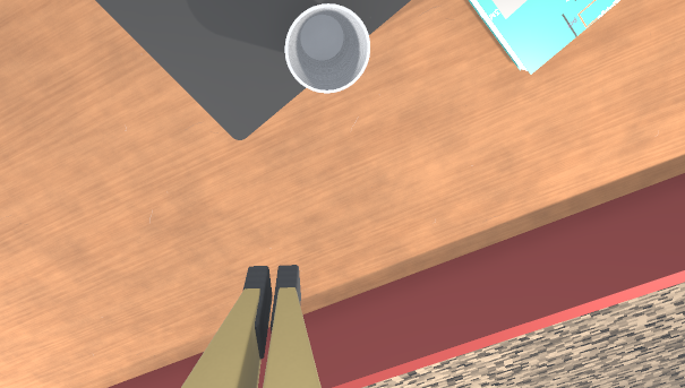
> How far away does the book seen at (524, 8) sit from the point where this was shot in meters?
0.423 m
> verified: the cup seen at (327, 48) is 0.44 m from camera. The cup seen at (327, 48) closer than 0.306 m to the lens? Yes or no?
No
